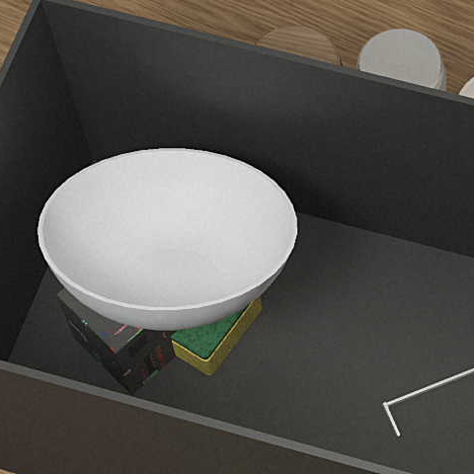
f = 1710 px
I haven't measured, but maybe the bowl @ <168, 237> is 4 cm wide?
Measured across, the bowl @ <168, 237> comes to 17 cm.
